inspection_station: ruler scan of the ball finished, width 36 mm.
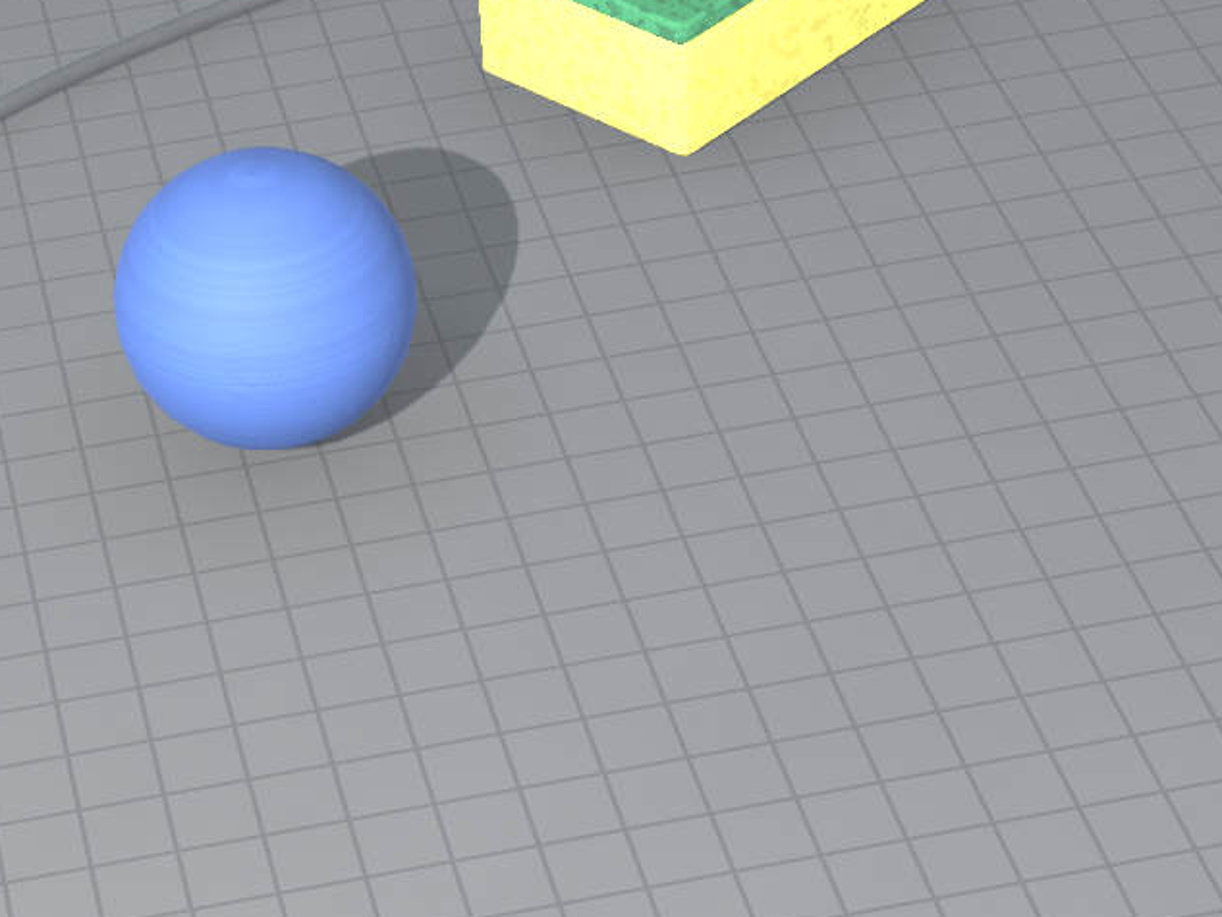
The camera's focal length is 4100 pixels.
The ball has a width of 36 mm.
